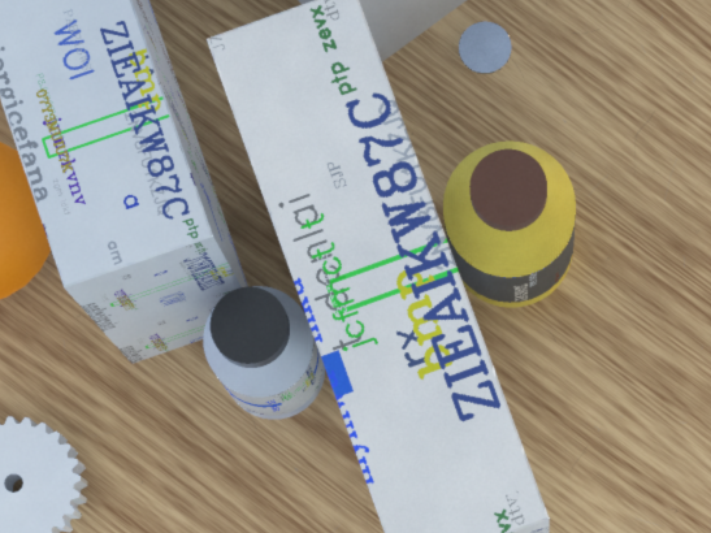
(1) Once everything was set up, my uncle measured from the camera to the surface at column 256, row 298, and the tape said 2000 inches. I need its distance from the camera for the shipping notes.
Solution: That 2000 inches doesn't fit this picture. I'd estimate 53.3 inches.
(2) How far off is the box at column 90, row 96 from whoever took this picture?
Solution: It's 50.6 inches away.
